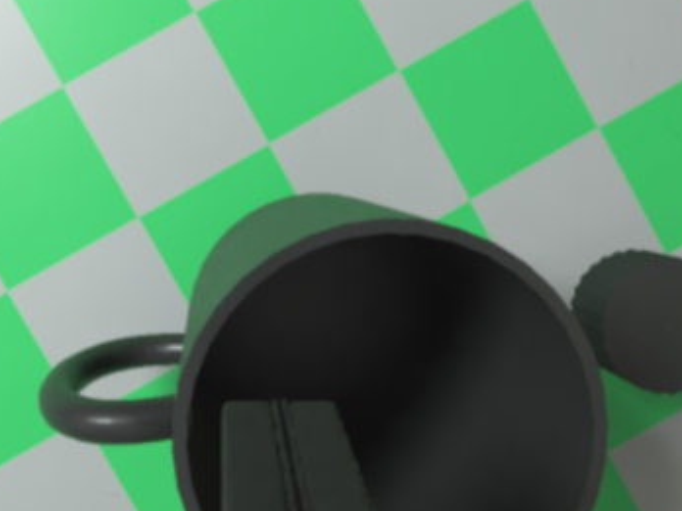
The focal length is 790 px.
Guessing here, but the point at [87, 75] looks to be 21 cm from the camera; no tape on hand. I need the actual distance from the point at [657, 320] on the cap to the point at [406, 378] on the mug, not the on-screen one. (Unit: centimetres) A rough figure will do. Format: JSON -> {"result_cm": 8}
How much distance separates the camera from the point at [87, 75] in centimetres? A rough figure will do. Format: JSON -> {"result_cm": 25}
